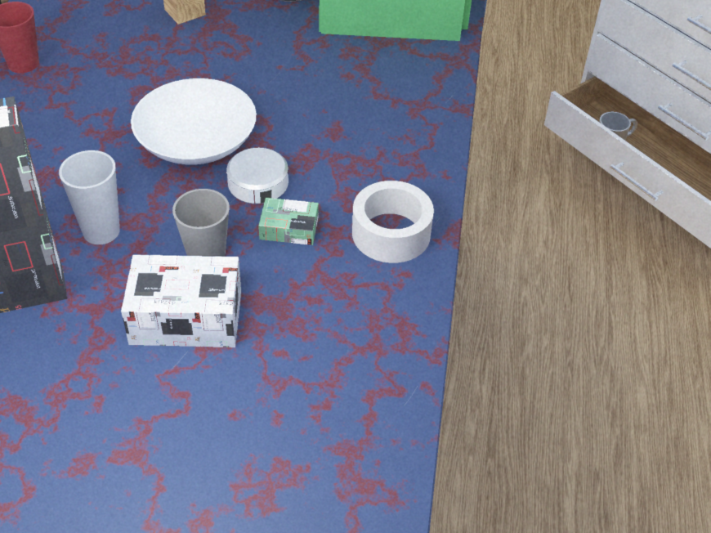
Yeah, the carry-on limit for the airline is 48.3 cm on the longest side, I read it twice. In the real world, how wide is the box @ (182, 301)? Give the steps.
Distance ≈ 115.8 cm
Edge pixels: (124, 299), (240, 302)
Apparent size = √((240 - 124)² + (302 - 299)²) = 116 px
Focal length ≈ 980 px
True size = distance × apparent size / focal length = 115.8 × 116 / 980 = 13.7 cm
